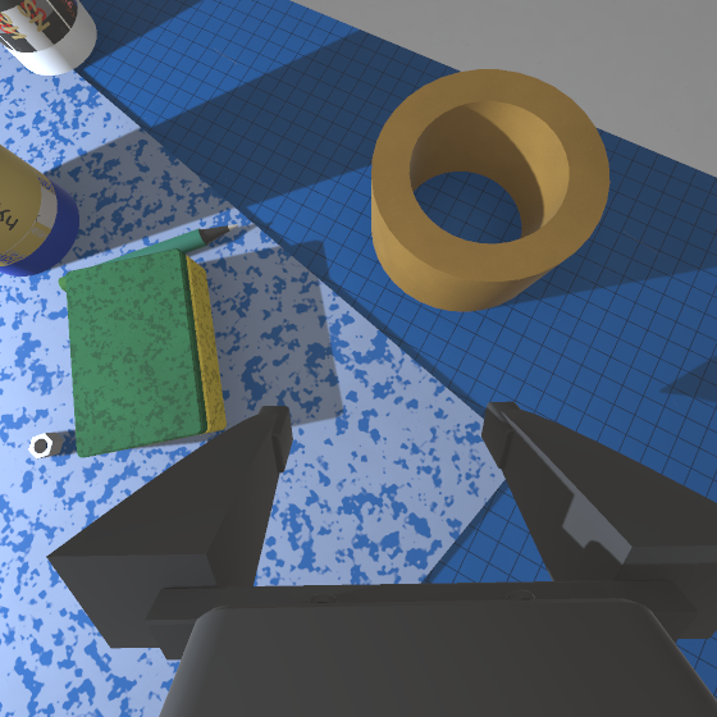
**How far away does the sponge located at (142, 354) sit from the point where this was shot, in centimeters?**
approximately 16.4 centimetres

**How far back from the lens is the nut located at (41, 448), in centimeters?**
approximately 18.5 centimetres

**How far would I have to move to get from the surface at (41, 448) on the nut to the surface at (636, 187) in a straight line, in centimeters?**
approximately 39.7 centimetres

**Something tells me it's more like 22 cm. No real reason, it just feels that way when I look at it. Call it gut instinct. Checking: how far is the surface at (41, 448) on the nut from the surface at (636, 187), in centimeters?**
approximately 39.7 centimetres

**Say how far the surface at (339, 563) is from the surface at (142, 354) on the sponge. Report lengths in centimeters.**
approximately 15.4 centimetres

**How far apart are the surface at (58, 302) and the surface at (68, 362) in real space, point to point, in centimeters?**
approximately 4.1 centimetres

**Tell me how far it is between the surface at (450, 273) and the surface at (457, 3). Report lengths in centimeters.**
approximately 158.4 centimetres

